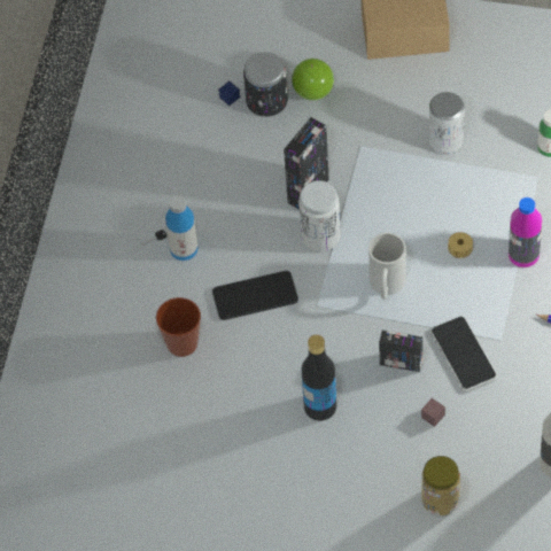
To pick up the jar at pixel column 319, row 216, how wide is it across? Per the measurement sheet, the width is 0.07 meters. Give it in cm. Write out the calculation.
Real size = 7.0 cm (as stated)
Answer: 7.0 cm
